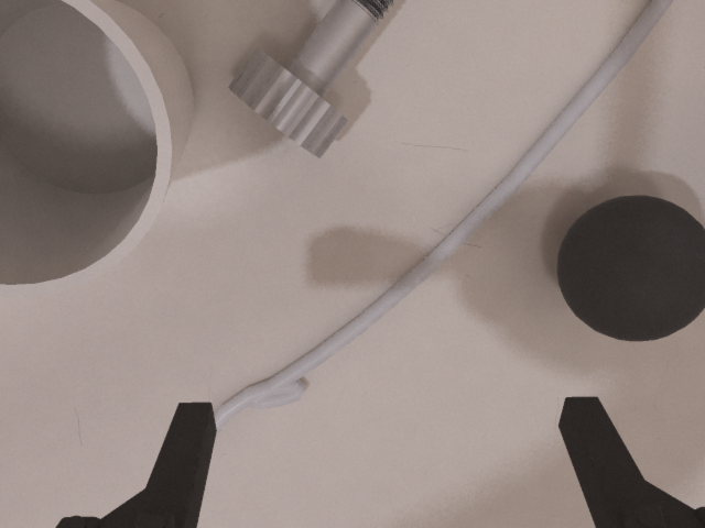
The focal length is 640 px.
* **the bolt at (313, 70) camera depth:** 205 millimeters.
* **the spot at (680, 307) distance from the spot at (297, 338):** 144 millimeters.
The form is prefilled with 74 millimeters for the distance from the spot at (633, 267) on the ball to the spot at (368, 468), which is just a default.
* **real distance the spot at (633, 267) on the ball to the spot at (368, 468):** 146 millimeters.
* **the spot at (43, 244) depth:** 170 millimeters.
